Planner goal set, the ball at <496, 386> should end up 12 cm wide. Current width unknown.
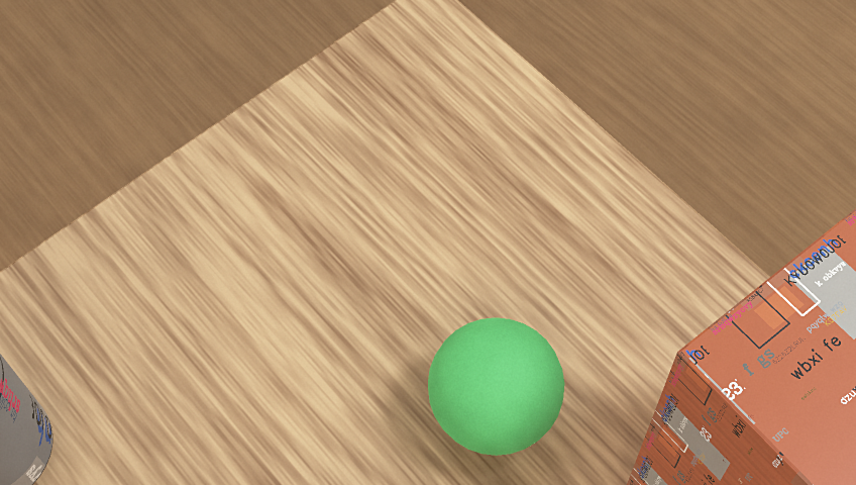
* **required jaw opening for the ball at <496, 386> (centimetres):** 5
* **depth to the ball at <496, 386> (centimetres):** 50
